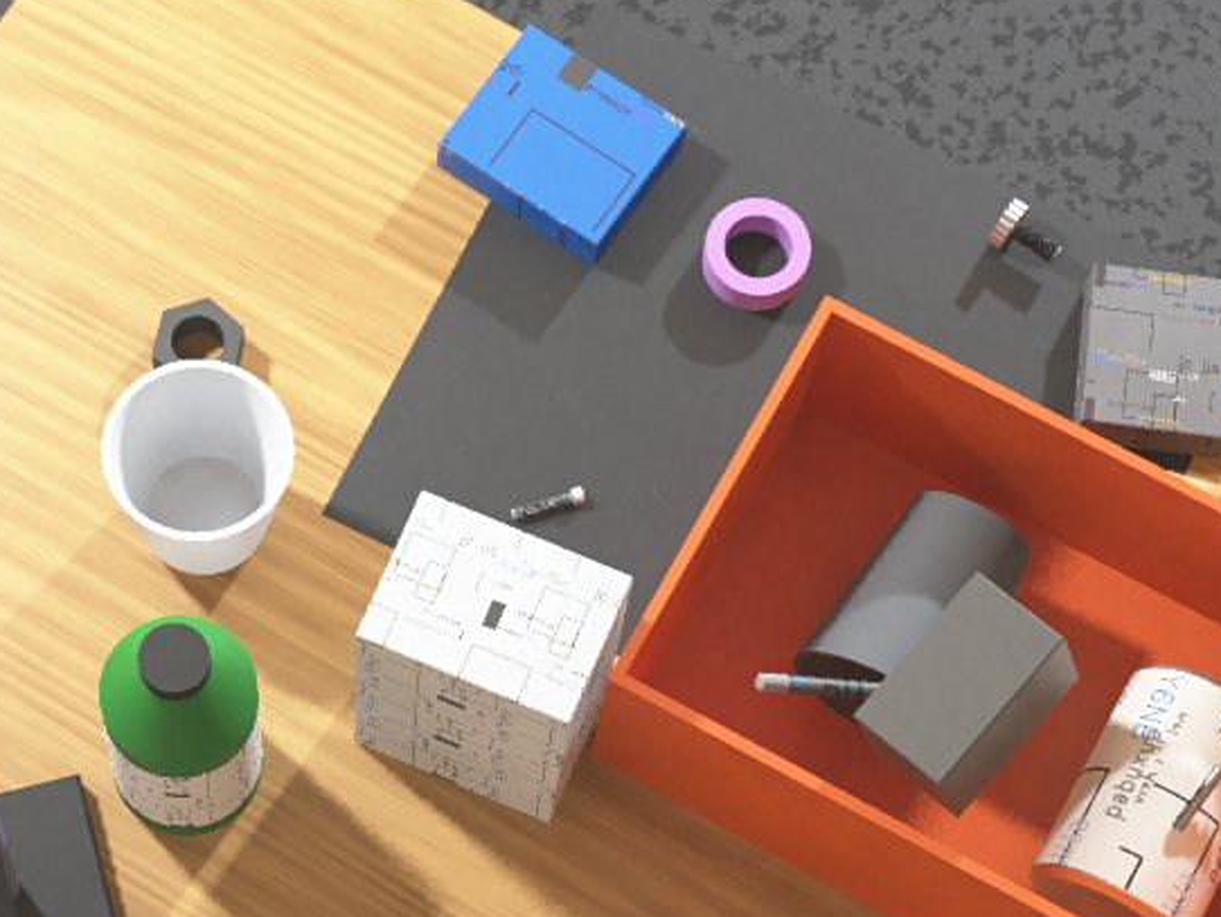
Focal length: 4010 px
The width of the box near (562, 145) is 9 centimeters.
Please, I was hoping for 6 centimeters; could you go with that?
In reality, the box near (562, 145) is 9 centimeters wide.
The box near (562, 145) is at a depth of 186 centimeters.
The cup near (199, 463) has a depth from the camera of 184 centimeters.
